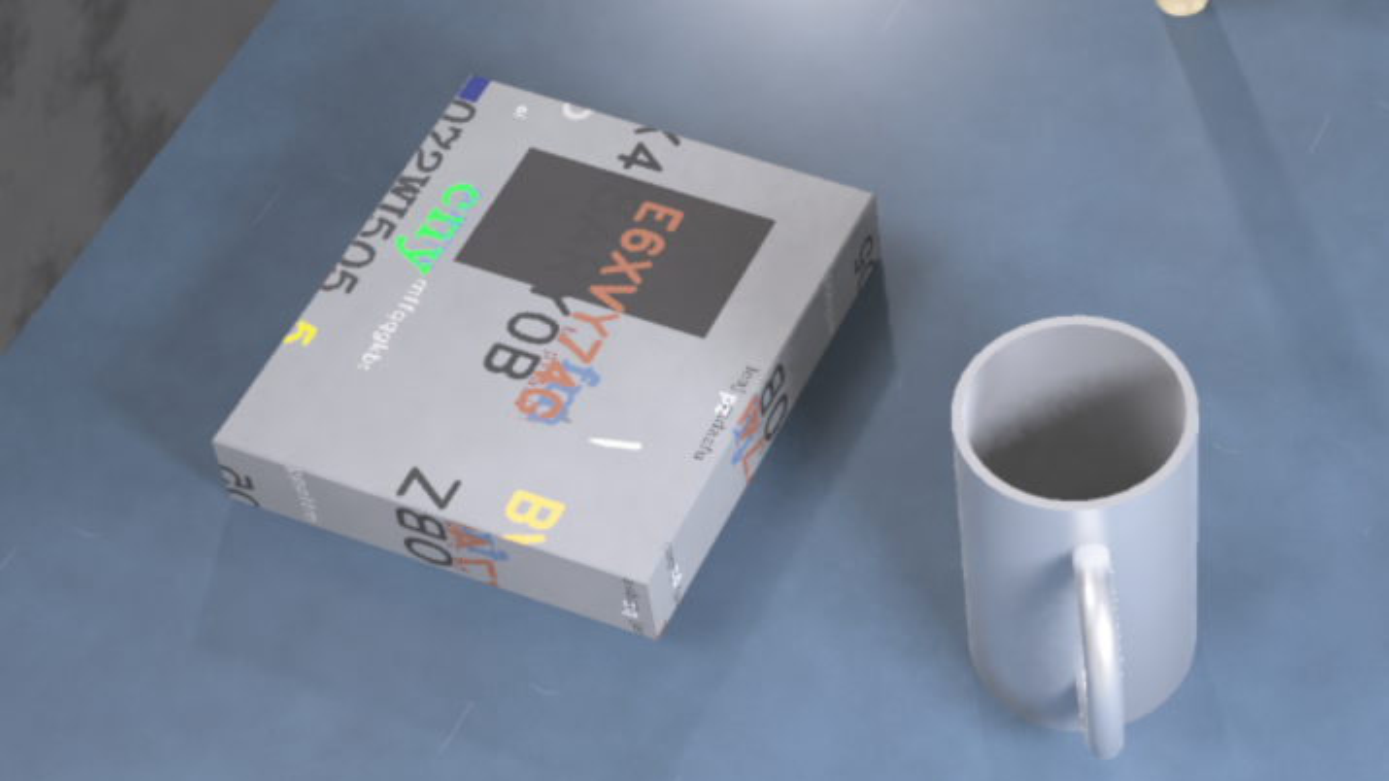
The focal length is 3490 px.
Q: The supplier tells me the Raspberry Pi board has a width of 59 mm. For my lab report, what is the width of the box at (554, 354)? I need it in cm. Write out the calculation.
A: Depth ≈ 104.9 cm
Endpoints: (332, 271), (782, 423)
Apparent size = √((782 - 332)² + (423 - 271)²) = 475 px
Real size = depth × apparent size / focal length = 104.9 × 475 / 3490 = 14.3 cm
